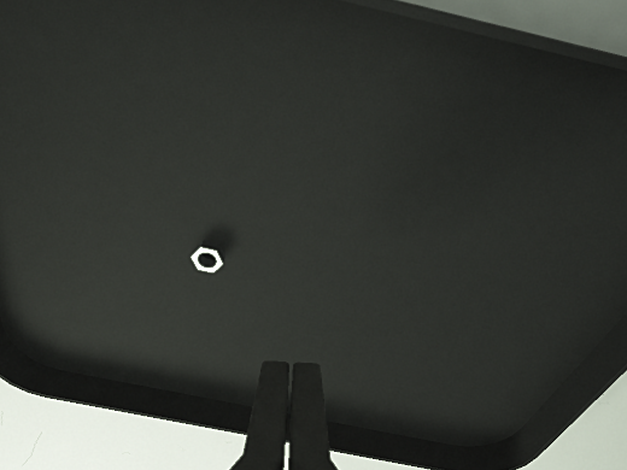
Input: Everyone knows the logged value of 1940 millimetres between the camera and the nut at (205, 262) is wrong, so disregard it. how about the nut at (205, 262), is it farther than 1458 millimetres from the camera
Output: No
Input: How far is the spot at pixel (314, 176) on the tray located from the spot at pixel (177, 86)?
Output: Approx. 47 millimetres
